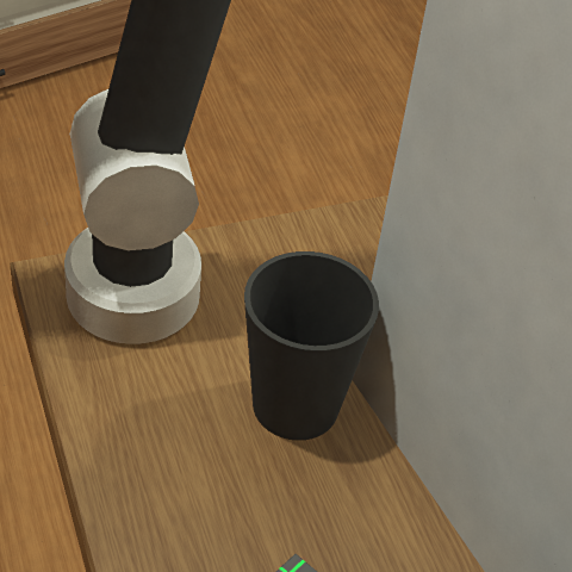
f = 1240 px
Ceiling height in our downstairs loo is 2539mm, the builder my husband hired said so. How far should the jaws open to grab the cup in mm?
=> Approximately 60mm.
